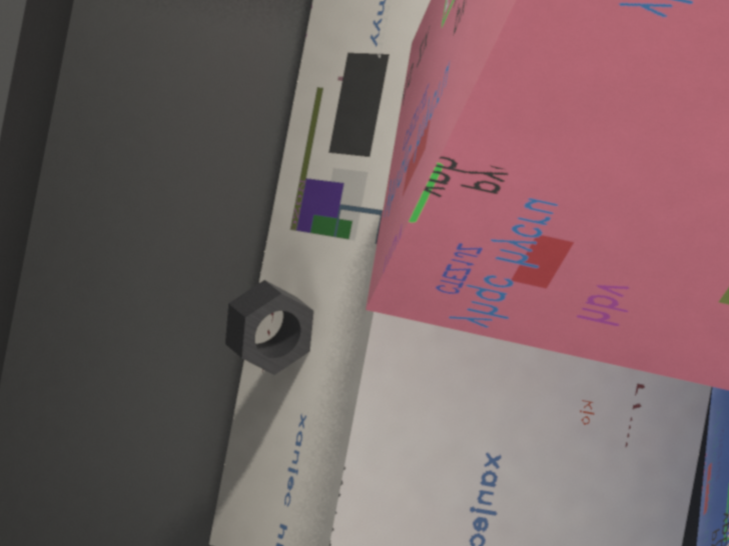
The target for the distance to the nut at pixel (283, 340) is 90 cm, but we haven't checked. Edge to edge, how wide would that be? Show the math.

Depth ≈ 78.5 cm
Opposite edges: (228, 305), (309, 349)
Span in the image = √((309 - 228)² + (349 - 305)²) = 92 px
Focal length ≈ 3740 px
Actual span = depth · span in the image / focal length = 78.5 · 92 / 3740 = 1.9 cm
